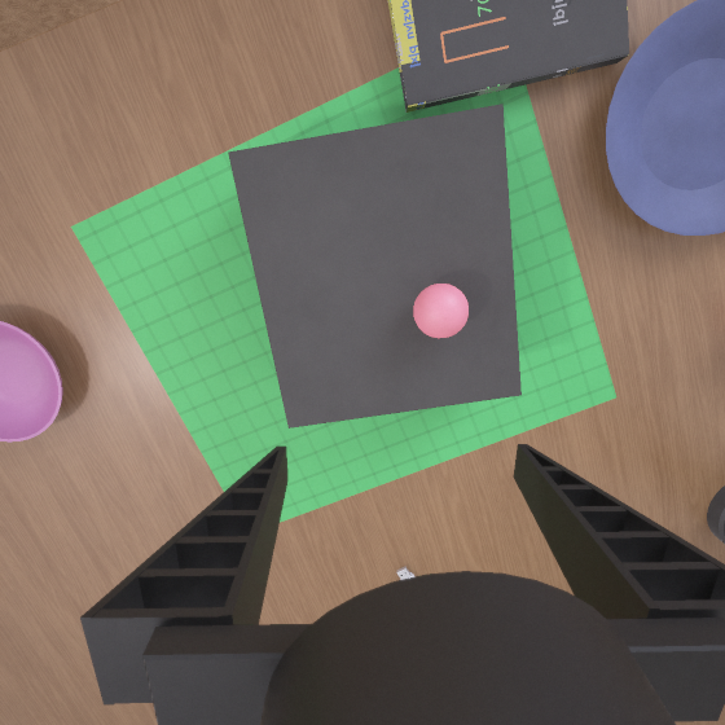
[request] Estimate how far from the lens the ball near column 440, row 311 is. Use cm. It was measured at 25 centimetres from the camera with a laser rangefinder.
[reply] 25 centimetres
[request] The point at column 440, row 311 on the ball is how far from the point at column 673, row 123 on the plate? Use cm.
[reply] 23.2 centimetres
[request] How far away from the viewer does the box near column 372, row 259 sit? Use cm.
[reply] 27.4 centimetres
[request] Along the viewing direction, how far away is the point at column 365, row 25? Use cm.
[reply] 30.4 centimetres
